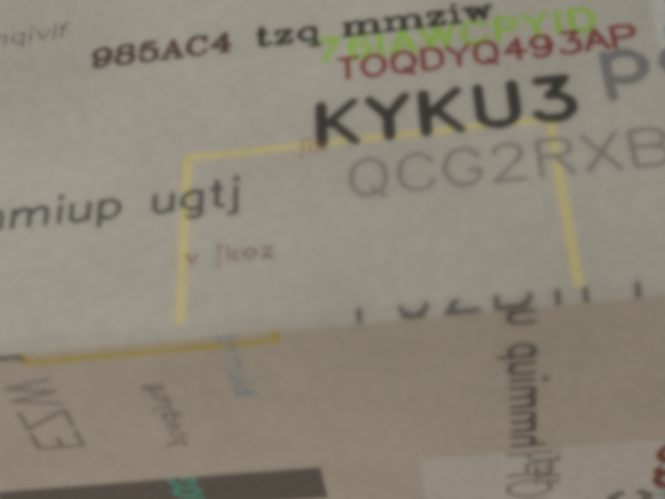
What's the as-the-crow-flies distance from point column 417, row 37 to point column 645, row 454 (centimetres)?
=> 4.1 centimetres
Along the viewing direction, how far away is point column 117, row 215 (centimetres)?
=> 10.9 centimetres
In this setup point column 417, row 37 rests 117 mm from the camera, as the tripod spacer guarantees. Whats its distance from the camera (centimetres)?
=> 11.7 centimetres
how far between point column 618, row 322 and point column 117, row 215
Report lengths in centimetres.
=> 4 centimetres
